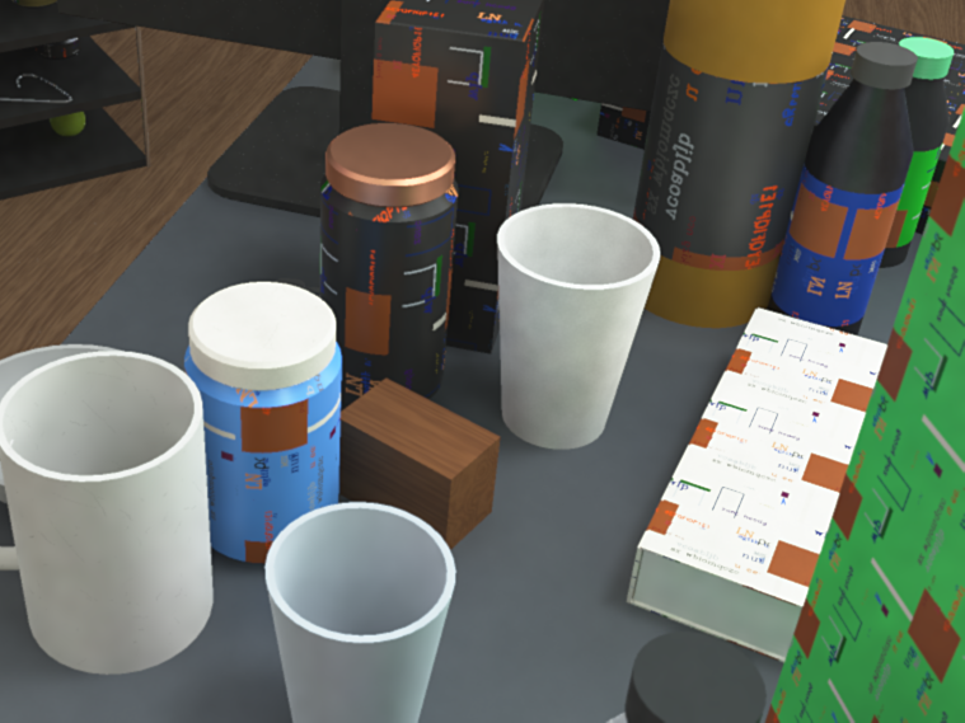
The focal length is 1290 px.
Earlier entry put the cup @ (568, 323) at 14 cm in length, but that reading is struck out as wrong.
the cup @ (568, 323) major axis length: 12.2 cm
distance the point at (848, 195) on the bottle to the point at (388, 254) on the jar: 25.7 cm
